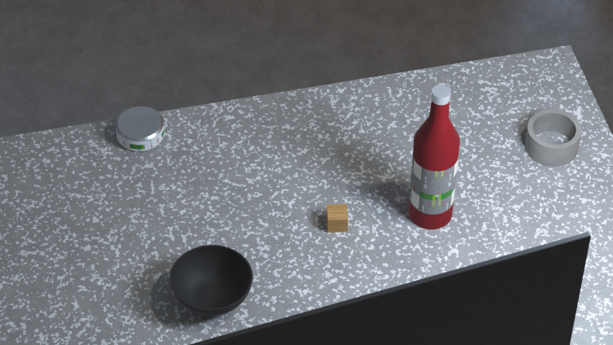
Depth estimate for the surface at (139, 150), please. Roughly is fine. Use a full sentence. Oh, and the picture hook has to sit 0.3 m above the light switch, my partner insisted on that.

The distance between the lens and the surface at (139, 150) is 3.3 m.

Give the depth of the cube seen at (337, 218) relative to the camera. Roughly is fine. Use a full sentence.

Measured from the camera, the cube seen at (337, 218) is 3.1 m away.

